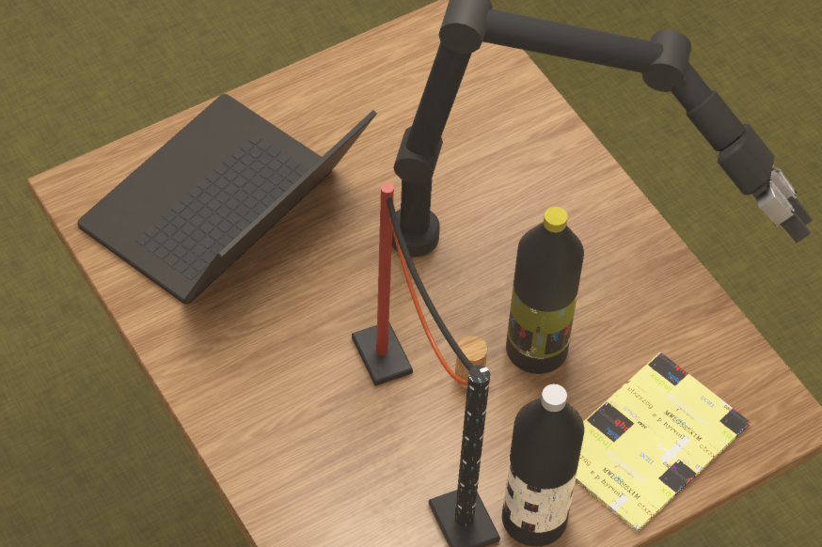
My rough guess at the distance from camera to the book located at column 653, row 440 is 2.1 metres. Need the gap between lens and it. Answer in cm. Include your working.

True span: about 16.2 cm
Edge pixels: (610, 397), (690, 480)
Span in pixels = sqrt((690 - 610)^2 + (480 - 397)^2) = 115 px
Focal length: about 2070 px
Depth = focal length * true span / span in pixels = 2070 * 16.2 / 115 = 291.6 cm
